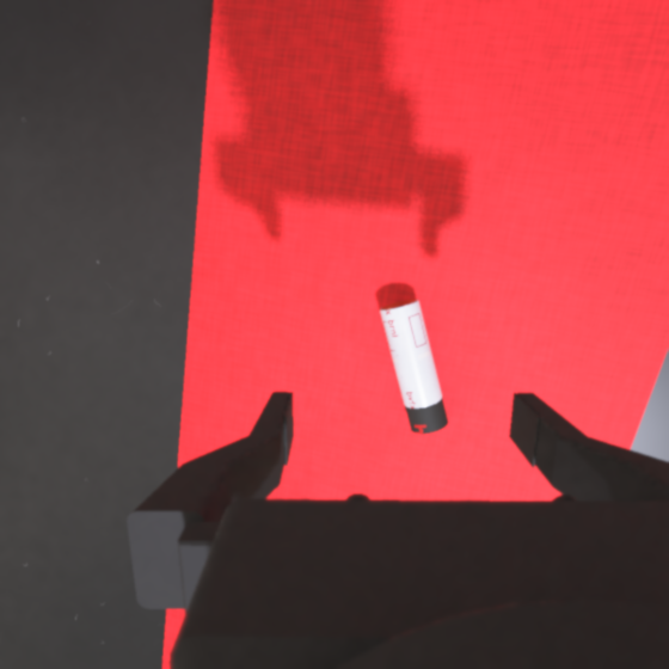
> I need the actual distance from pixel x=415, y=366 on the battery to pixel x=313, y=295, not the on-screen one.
~71 mm
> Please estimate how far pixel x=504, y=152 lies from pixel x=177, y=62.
~180 mm
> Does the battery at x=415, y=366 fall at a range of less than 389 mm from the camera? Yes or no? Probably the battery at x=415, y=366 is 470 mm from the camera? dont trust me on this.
Yes
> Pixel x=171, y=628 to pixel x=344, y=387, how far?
~244 mm
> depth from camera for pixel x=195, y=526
~83 mm
